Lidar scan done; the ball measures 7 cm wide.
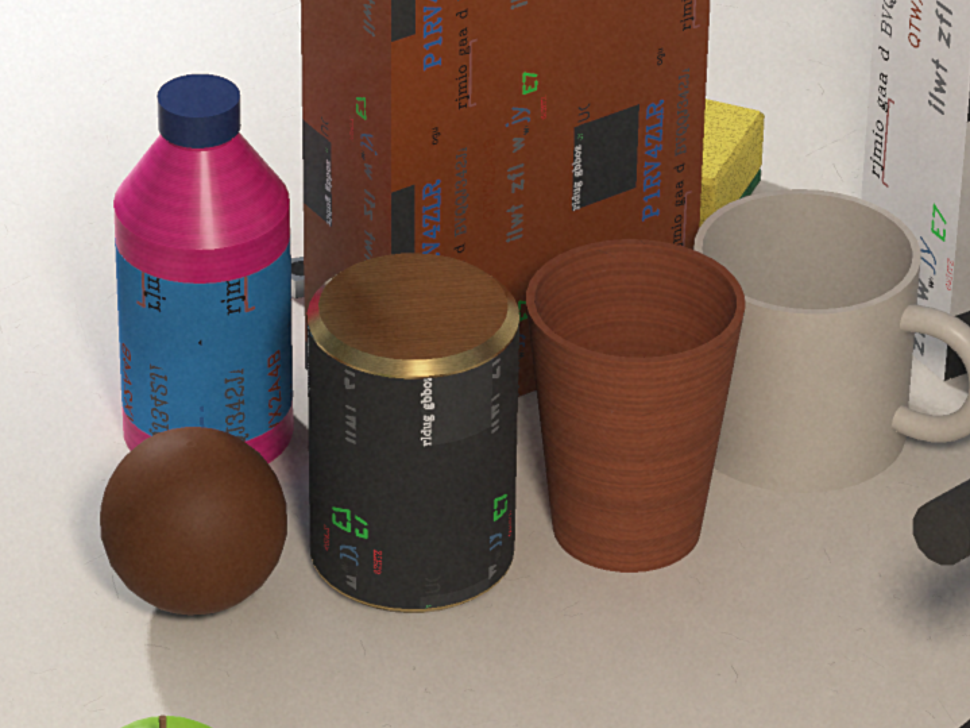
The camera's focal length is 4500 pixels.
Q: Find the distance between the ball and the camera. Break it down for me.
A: Real size = 7.0 cm (as stated)
Edge pixels: (100, 520), (286, 520)
Apparent size = 286 - 100 = 186 px
Depth = focal length * real size / apparent size = 4500 * 7.0 / 186 = 169.4 cm
